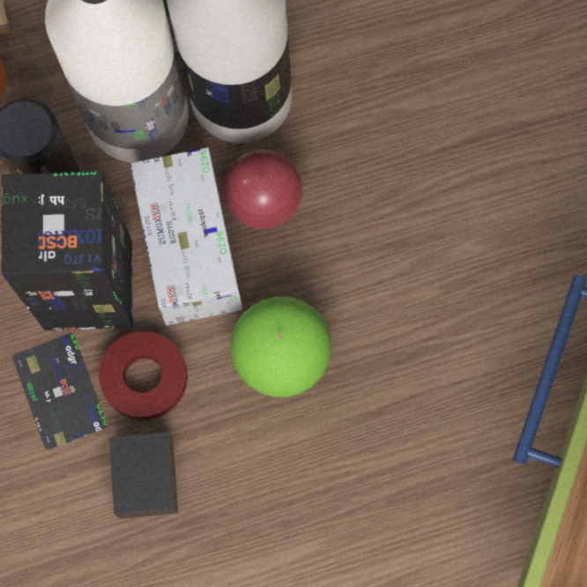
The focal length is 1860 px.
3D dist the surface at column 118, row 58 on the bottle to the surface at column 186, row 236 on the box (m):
0.2
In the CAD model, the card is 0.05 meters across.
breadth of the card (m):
0.05
